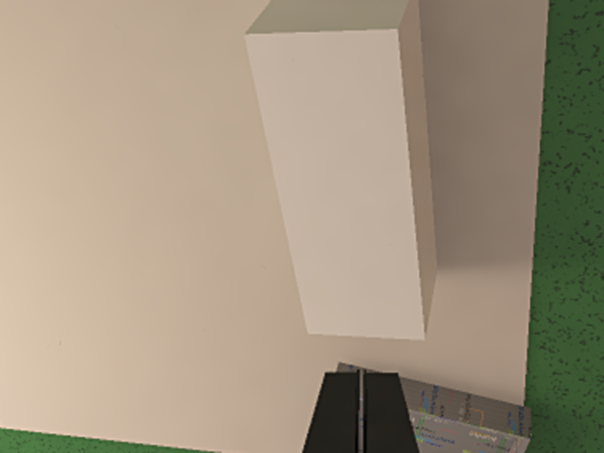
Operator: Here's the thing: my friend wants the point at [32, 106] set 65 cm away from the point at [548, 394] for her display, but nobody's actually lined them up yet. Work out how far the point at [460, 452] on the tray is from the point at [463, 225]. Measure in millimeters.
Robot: 185
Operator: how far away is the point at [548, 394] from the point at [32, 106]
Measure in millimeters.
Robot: 339
